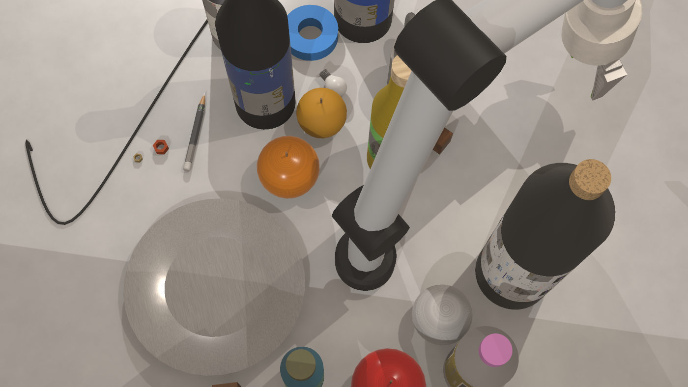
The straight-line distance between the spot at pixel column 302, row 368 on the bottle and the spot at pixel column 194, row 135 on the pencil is 33.8 centimeters.
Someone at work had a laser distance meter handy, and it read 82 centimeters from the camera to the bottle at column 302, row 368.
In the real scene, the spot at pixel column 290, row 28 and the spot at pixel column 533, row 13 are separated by 50.3 centimeters, point to point.
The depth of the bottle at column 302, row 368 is 82 centimeters.
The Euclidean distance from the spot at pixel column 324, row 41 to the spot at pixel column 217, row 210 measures 26 centimeters.
